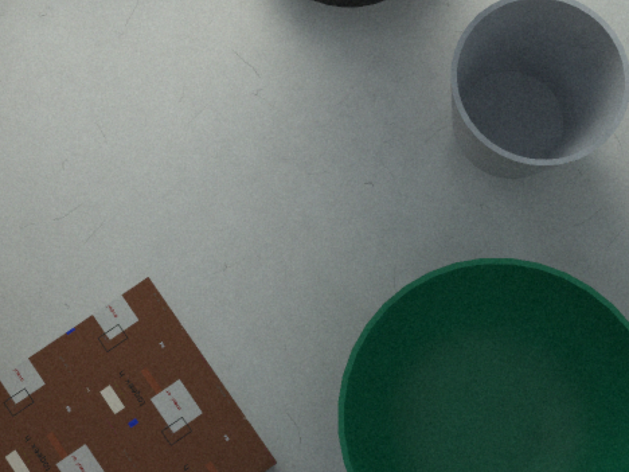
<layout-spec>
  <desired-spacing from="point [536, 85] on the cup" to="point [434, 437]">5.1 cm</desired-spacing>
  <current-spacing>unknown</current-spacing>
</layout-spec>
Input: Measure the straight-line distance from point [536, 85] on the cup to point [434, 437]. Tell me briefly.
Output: Roughly 19.8 cm.
